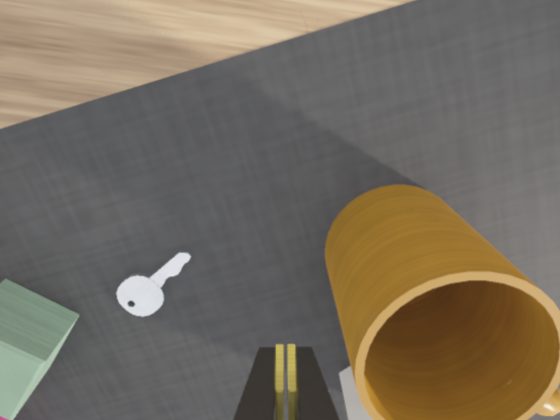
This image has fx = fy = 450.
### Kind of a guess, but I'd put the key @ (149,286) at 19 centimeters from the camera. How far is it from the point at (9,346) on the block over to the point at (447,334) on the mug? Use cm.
approx. 19.5 centimeters

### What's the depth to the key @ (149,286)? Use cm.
approx. 22.9 centimeters

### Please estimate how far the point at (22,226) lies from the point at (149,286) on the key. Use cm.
approx. 6.7 centimeters

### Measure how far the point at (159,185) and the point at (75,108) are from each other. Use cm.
approx. 4.9 centimeters

